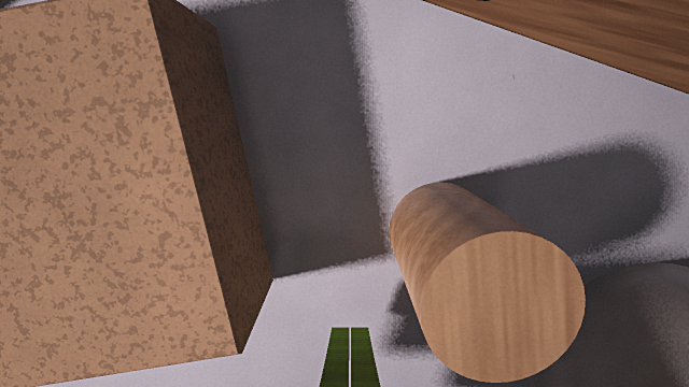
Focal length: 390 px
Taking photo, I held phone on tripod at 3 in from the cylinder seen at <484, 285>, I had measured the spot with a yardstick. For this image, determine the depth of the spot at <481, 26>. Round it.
5 in
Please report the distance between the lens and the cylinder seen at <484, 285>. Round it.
3 in
